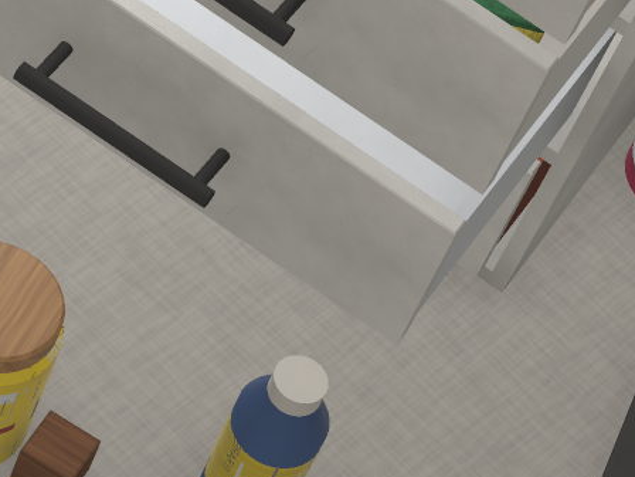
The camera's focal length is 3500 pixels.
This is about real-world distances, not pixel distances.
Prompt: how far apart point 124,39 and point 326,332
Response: Around 0.28 meters.

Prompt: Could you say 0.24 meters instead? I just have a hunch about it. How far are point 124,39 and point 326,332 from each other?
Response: Just about 0.28 meters.

